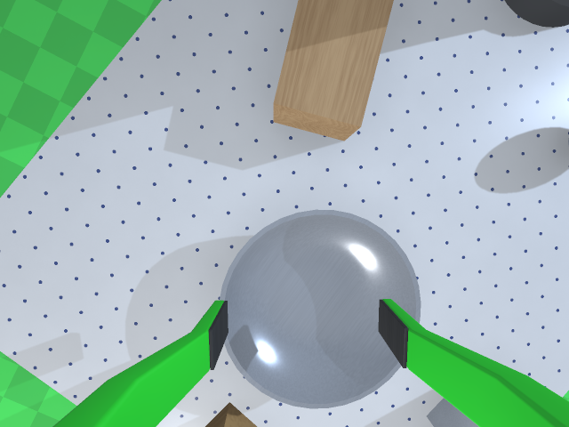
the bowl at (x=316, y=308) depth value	173 mm.
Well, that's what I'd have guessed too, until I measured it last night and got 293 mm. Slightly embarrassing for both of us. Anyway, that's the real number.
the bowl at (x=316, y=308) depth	293 mm.
